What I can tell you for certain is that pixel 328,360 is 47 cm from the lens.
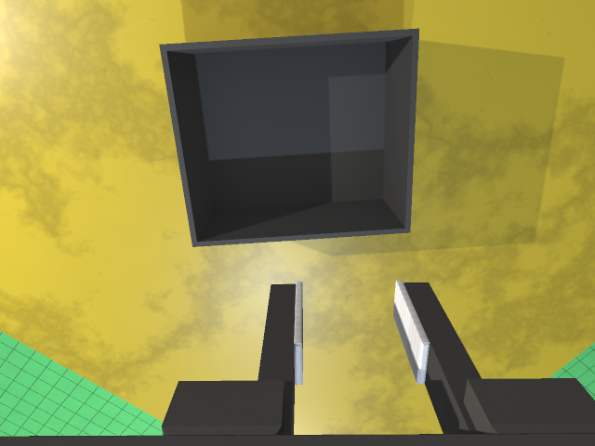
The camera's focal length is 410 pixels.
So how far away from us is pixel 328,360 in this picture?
47 cm
